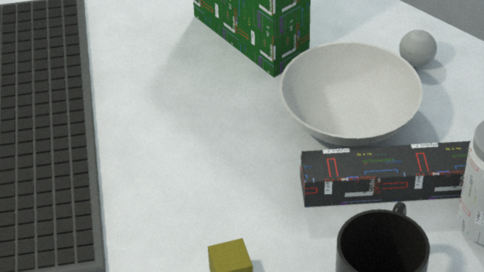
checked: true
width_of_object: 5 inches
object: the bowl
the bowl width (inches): 5
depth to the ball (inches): 38
